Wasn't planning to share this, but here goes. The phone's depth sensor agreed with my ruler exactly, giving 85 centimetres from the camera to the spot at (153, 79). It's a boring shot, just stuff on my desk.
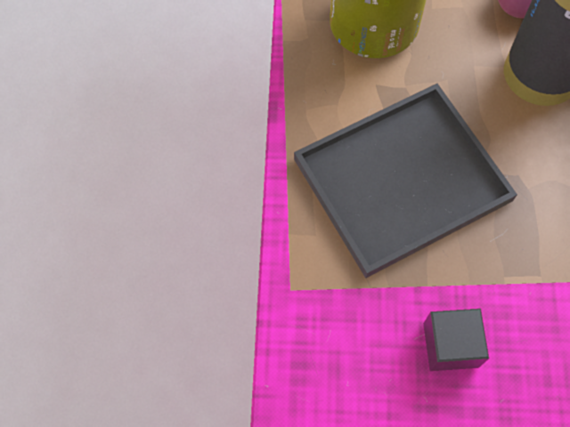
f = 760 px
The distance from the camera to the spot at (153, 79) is 85 centimetres.
